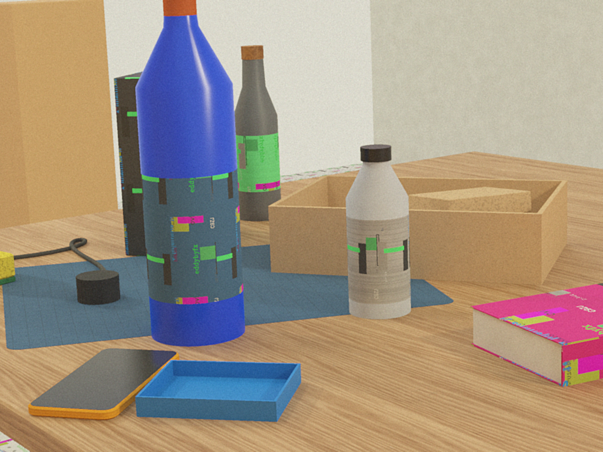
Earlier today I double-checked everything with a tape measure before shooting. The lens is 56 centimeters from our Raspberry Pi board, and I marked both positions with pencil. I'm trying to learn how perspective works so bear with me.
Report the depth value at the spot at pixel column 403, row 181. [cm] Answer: 154.1 centimeters
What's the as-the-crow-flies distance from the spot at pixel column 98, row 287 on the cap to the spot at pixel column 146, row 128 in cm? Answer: 24.3 centimeters
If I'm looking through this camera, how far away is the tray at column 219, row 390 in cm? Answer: 101.8 centimeters
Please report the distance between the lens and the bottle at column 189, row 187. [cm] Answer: 111.7 centimeters
